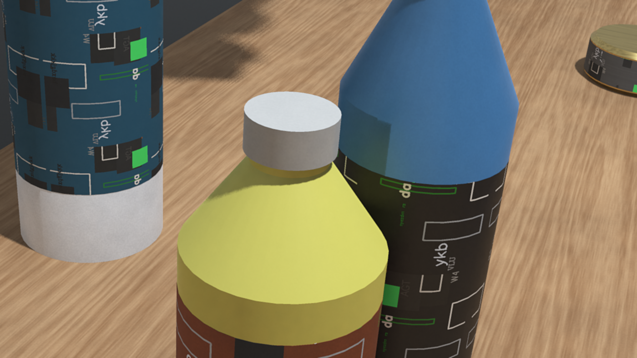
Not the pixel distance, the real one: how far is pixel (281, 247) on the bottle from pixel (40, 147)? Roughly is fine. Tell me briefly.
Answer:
From pixel (281, 247) on the bottle to pixel (40, 147) it is 22 cm.
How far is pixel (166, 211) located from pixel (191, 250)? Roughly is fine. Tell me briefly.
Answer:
The straight-line distance between pixel (166, 211) and pixel (191, 250) is 25 cm.
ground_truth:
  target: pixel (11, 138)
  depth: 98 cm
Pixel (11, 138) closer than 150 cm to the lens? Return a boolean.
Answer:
True
